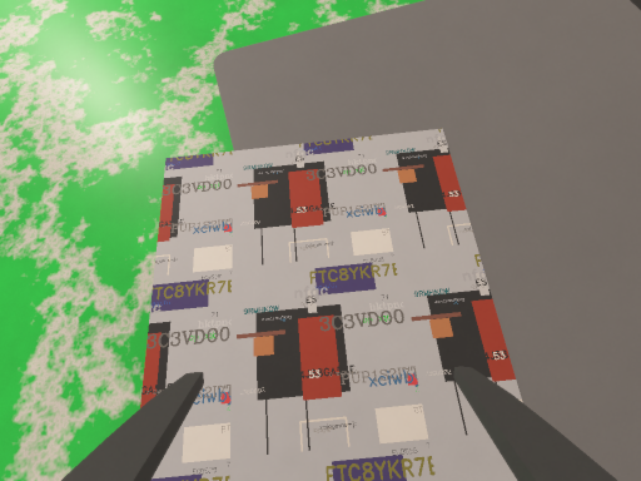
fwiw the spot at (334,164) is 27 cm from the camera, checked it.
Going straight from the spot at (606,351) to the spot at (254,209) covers 26 cm.
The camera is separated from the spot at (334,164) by 27 cm.
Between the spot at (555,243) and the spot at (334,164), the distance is 17 cm.
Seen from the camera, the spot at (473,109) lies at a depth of 28 cm.
